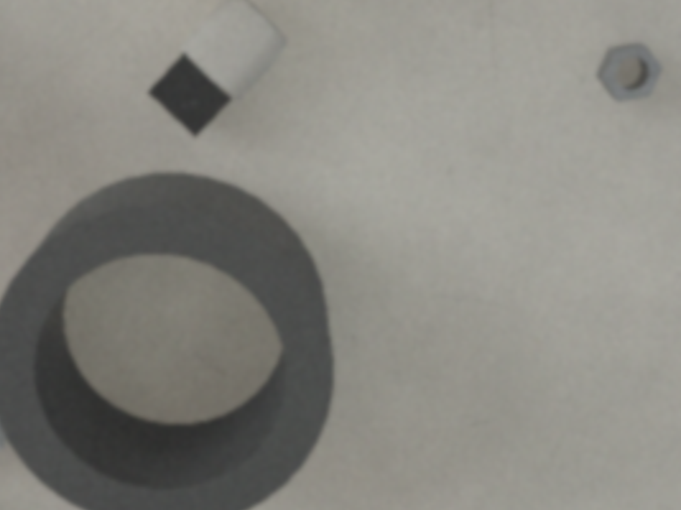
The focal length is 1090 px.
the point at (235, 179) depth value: 35.6cm
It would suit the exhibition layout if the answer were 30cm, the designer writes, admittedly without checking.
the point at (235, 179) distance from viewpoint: 35.6cm
